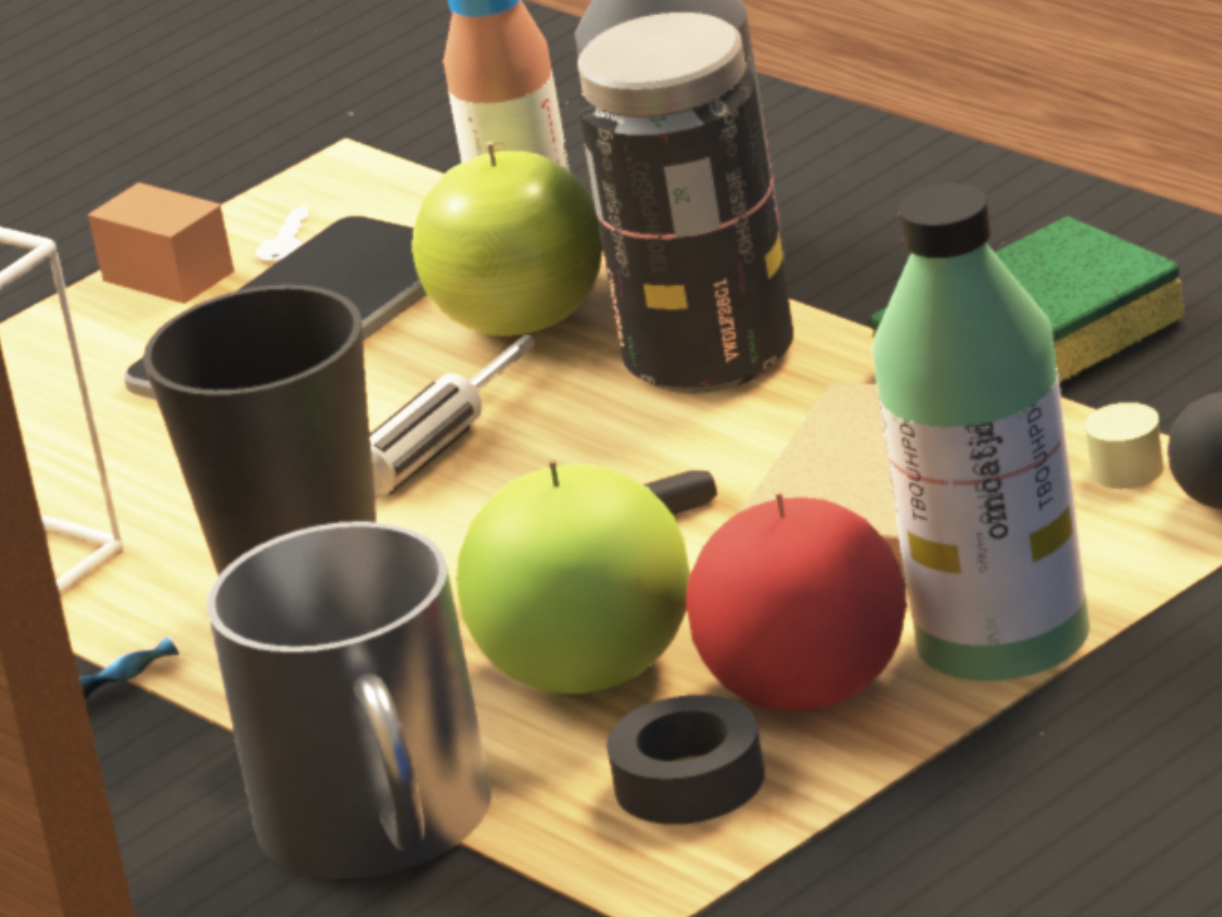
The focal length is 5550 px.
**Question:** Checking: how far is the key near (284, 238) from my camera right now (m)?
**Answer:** 2.34 m

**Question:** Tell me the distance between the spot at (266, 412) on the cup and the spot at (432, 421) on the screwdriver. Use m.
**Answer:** 0.17 m

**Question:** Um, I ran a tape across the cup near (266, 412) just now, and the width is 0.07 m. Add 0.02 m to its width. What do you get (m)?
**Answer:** 0.09 m

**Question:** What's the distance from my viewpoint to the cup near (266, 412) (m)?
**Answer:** 1.89 m

